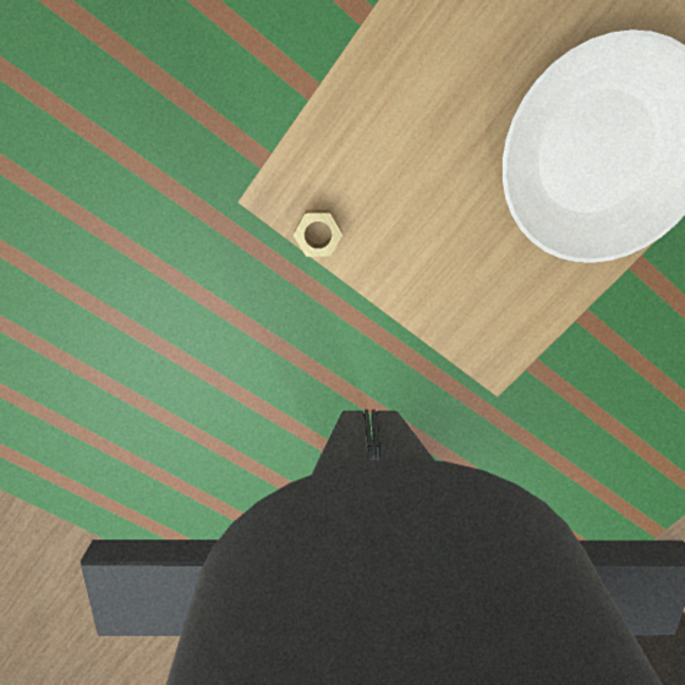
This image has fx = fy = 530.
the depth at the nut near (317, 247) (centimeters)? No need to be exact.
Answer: 40 cm.
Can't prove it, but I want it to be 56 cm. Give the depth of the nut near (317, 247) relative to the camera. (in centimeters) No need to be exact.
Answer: 40 cm.
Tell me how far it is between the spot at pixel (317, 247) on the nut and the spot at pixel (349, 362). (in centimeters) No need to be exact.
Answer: 11 cm.
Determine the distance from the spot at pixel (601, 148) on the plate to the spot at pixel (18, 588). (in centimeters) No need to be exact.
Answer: 196 cm.
